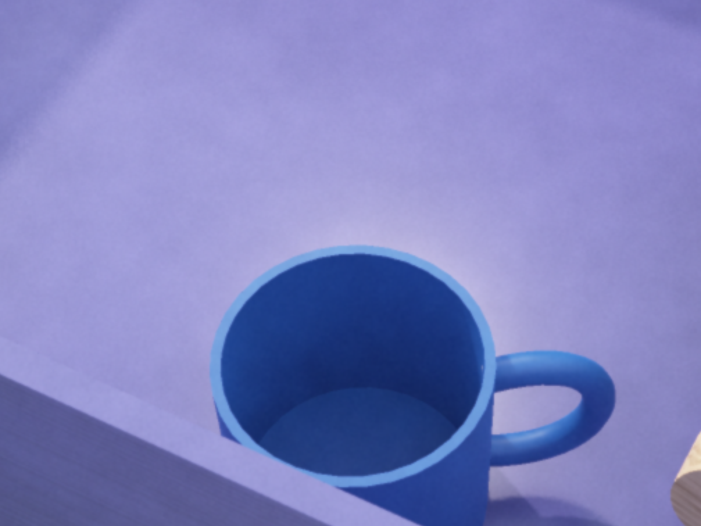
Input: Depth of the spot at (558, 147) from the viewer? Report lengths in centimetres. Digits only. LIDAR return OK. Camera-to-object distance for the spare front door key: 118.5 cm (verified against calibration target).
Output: 60
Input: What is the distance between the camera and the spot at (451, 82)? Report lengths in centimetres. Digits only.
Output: 62
